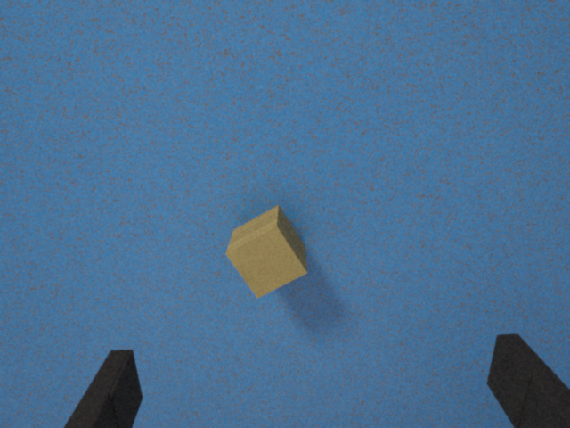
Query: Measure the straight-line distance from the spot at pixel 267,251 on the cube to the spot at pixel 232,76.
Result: 0.094 m
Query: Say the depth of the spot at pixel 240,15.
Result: 0.209 m
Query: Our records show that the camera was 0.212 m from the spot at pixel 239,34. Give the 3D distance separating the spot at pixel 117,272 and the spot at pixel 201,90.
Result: 0.127 m
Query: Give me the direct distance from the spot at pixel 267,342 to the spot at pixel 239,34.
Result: 0.192 m
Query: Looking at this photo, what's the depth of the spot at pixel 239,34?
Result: 0.212 m
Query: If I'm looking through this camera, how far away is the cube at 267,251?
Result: 0.221 m
